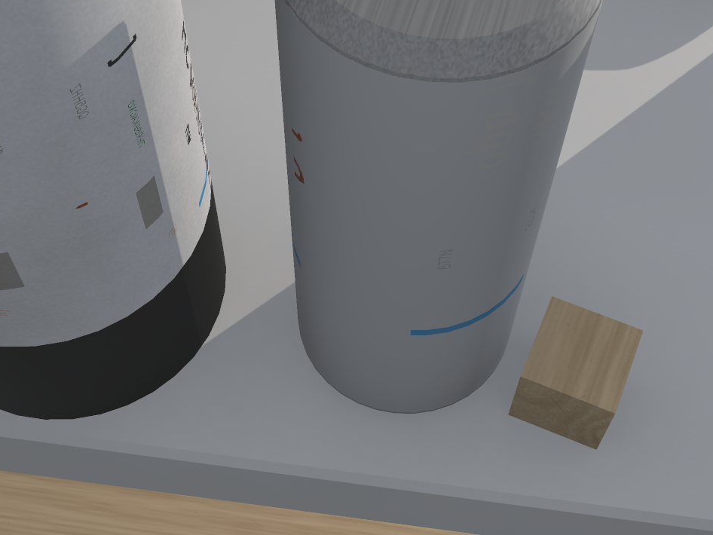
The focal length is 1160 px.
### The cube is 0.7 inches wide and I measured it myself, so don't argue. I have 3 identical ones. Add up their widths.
That would be 2.1 inches.

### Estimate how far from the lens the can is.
5.7 inches.

